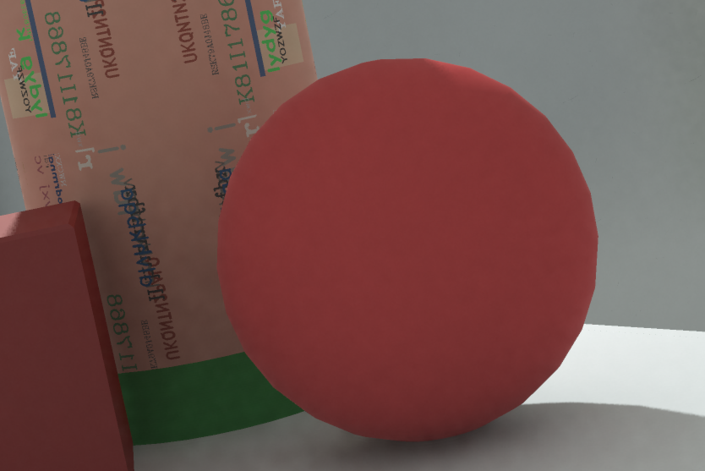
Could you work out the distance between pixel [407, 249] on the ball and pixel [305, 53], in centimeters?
9.6 cm
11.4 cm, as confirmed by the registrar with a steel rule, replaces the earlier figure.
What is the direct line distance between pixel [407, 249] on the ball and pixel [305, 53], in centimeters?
11.4 cm
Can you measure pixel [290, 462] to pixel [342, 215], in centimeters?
6.8 cm
